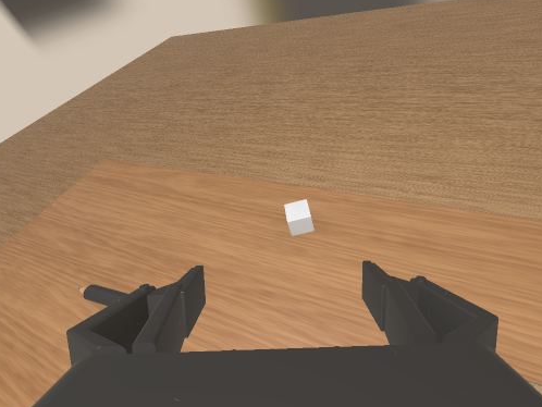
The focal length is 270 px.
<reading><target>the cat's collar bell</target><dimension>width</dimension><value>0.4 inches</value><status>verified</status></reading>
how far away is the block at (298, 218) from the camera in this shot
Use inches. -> 11 inches, roughly.
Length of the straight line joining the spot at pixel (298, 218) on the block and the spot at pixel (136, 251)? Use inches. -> About 8.3 inches, straight-line.
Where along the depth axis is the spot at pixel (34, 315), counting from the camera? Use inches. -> 12.6 inches.
